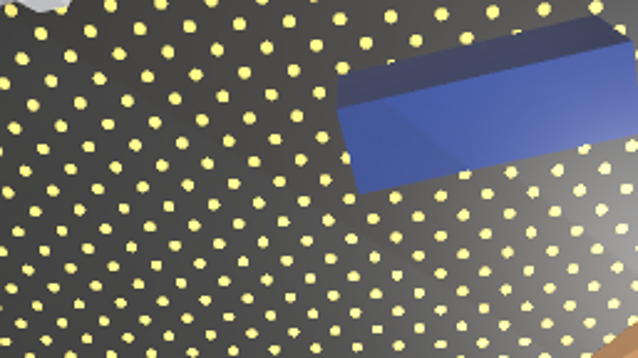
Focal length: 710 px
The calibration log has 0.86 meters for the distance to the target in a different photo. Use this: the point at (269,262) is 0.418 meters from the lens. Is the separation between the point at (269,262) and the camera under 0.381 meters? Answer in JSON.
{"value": false}
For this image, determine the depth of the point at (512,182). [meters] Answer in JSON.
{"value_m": 0.388}
